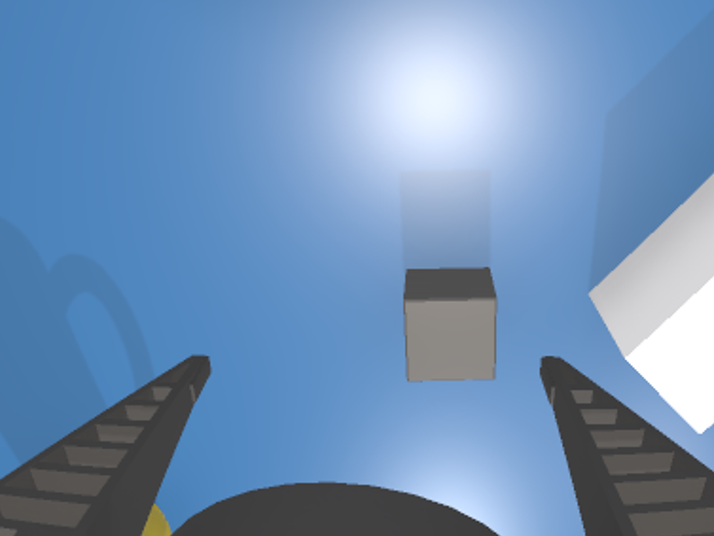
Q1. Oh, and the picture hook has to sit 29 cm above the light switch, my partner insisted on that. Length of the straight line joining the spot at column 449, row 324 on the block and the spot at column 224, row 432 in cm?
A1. It comes to 12 cm.

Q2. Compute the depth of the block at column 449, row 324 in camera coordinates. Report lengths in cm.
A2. The depth is 23 cm.

